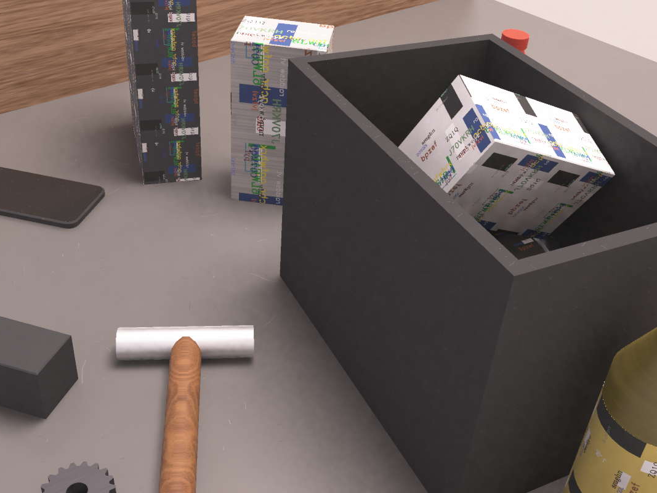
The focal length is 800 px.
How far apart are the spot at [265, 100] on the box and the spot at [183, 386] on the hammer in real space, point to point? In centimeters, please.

The distance is about 31.6 cm.

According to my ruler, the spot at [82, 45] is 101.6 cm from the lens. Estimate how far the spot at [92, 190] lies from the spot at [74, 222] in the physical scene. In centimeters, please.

Straight line: 6 cm.

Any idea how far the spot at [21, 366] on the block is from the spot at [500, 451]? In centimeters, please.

It comes to 34.4 cm.

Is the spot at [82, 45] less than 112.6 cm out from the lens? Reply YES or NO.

YES

